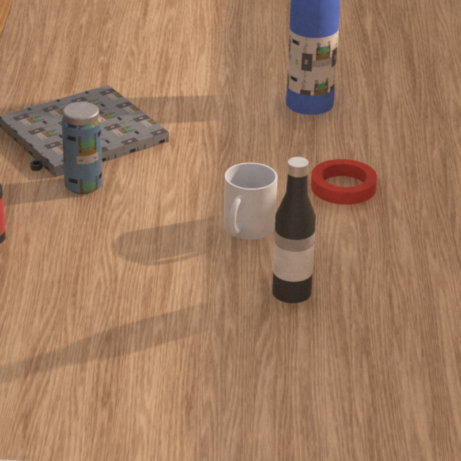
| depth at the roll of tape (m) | 2.64 |
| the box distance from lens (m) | 2.85 |
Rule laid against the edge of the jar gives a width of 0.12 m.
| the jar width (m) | 0.12 |
